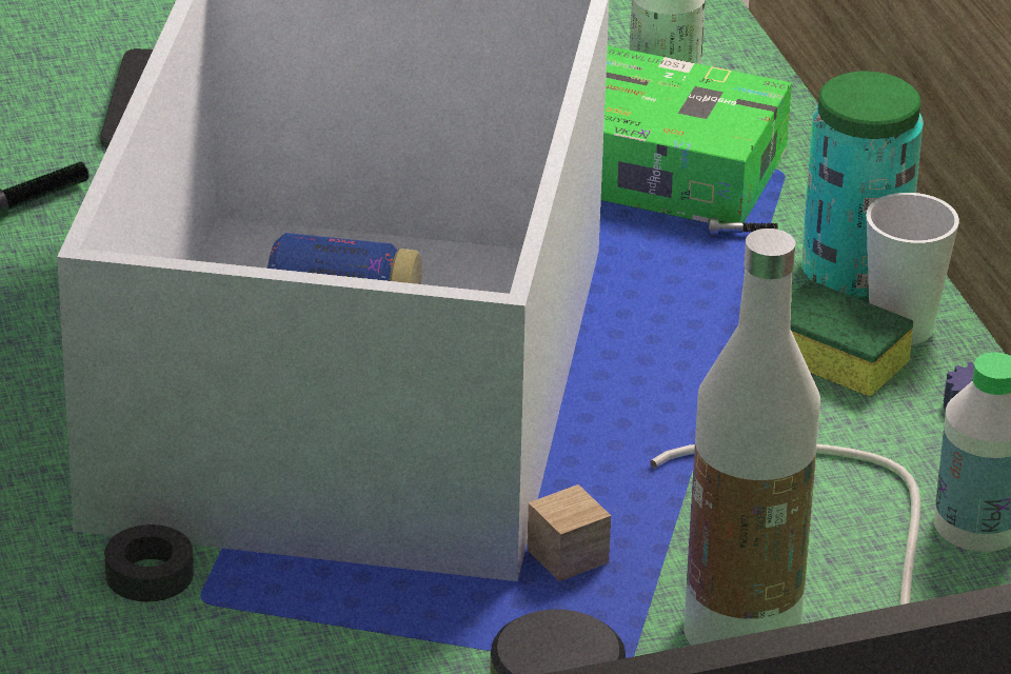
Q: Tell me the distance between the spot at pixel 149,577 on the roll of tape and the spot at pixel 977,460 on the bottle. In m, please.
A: 0.55 m
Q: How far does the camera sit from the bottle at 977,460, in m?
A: 2.42 m
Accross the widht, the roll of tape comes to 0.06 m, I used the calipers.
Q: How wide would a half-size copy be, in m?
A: 0.03 m
